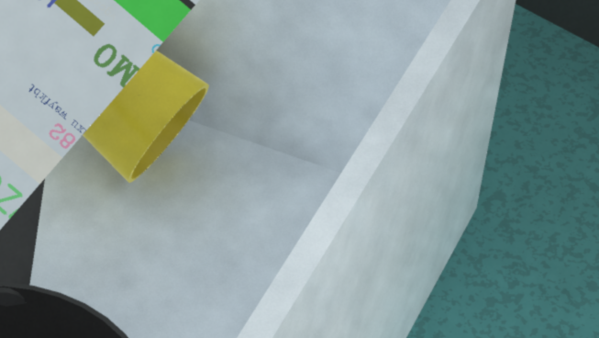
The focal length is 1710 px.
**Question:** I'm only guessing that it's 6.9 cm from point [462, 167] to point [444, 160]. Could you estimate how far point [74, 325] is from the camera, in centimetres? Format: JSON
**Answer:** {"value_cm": 87.9}

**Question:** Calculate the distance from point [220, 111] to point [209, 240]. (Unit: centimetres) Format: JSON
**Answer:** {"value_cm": 10}

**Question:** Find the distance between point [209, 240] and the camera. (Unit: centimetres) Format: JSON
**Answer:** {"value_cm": 103.8}

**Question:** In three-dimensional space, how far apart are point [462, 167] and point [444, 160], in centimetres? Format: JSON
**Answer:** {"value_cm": 6.2}

